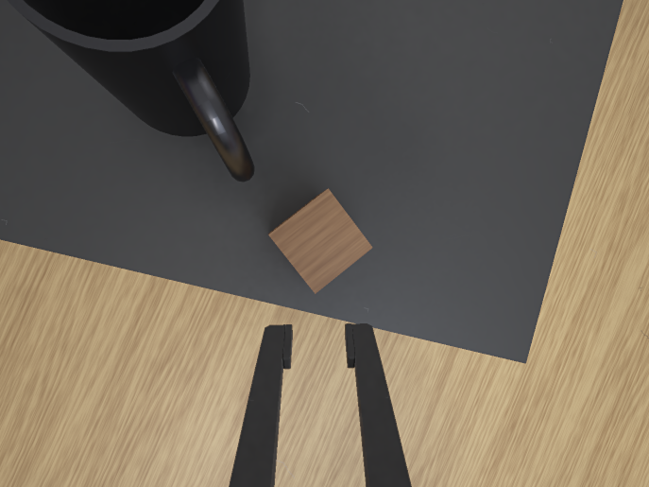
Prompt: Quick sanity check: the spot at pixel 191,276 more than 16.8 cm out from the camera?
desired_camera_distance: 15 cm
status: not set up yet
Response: Yes.

